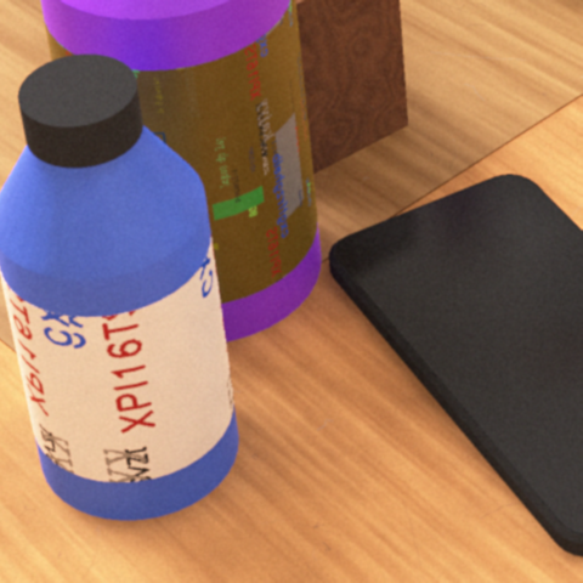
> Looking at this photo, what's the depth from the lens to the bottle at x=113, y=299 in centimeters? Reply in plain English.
The camera is separated from the bottle at x=113, y=299 by 65.1 cm.
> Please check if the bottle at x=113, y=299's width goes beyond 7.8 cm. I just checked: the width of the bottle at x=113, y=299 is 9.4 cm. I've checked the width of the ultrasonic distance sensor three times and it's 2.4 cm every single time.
Yes.
